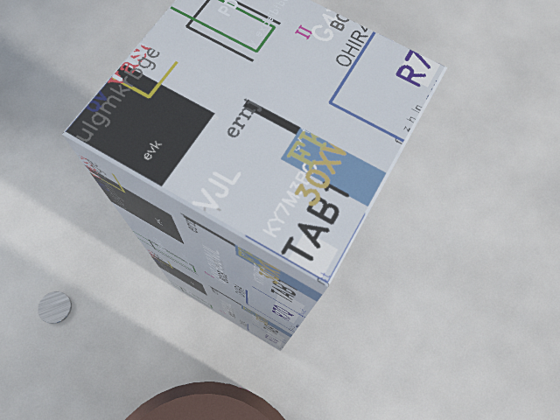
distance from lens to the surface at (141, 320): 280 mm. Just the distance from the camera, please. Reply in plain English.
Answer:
The range from the camera to the surface at (141, 320) is 280 mm.
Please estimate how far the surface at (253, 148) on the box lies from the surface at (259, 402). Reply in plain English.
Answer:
Between the surface at (253, 148) on the box and the surface at (259, 402), the distance is 97 mm.
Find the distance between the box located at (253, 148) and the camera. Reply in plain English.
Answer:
Along the camera's viewing axis, the box located at (253, 148) is 117 mm out.
